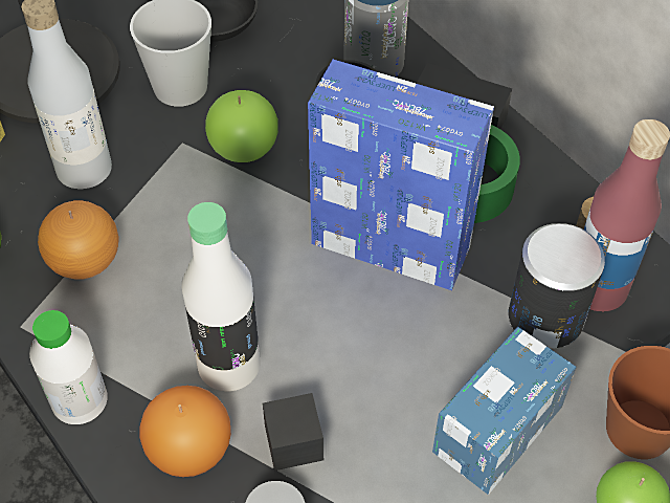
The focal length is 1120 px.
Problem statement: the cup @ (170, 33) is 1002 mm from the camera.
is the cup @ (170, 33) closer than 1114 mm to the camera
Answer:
yes
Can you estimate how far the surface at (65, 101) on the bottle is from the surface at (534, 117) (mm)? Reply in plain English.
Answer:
As the crow flies, the surface at (65, 101) on the bottle to the surface at (534, 117) is 571 mm.
